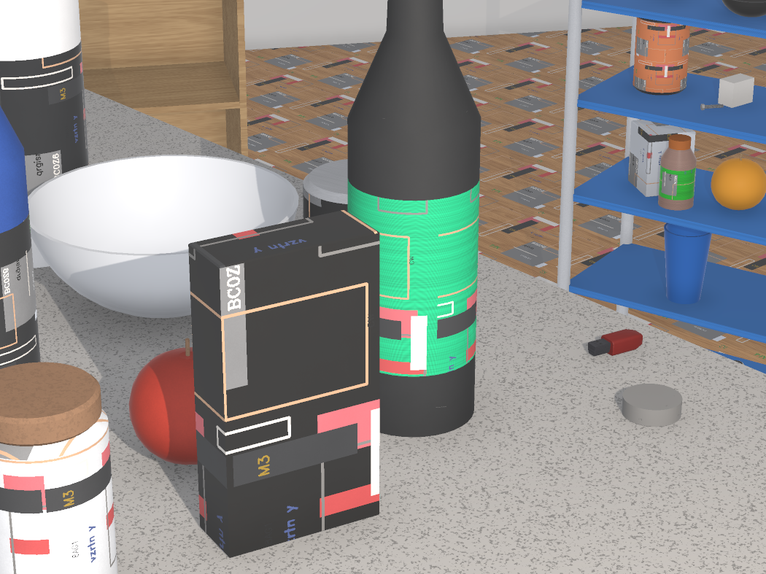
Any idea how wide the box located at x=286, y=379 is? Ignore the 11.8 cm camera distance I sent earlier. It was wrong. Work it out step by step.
Distance from the camera ~ 102.3 cm
Opposite edges: (194, 387), (378, 380)
Span in pixels = sqrt((378 - 194)**2 + (387 - 380)**2) = 184 px
Focal length ~ 1940 px
Real span = distance from the camera * span in pixels / focal length = 102.3 * 184 / 1940 = 9.7 cm
